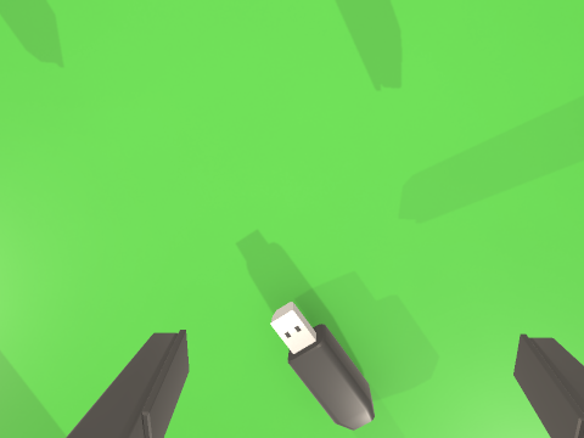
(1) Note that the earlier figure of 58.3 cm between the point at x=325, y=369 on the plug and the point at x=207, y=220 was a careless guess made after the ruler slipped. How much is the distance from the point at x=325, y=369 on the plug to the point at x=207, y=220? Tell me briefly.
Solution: 5.5 cm or so.
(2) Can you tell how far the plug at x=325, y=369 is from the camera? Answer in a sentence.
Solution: The plug at x=325, y=369 sits about 14.6 cm away.
